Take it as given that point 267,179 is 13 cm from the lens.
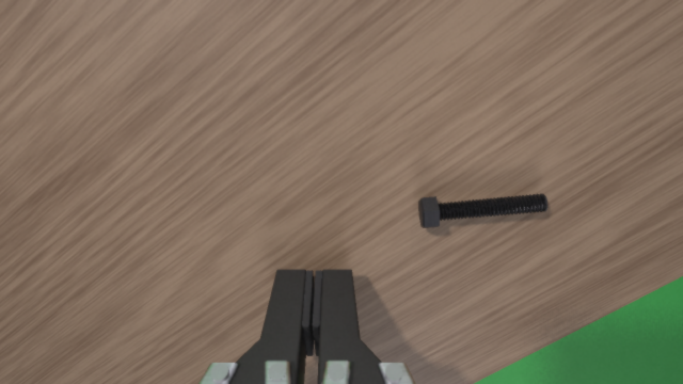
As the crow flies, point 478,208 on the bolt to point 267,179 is 7 cm.
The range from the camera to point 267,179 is 13 cm.
